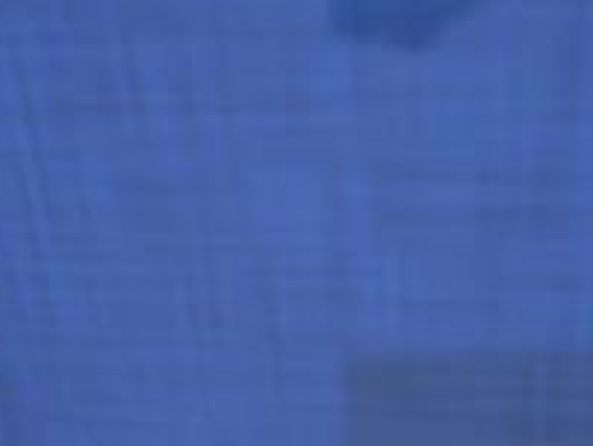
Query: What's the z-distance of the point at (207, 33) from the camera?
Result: The depth is 17.1 cm.
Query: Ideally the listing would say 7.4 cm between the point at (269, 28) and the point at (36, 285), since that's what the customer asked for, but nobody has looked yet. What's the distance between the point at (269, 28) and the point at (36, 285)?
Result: Roughly 8.1 cm in a straight line.
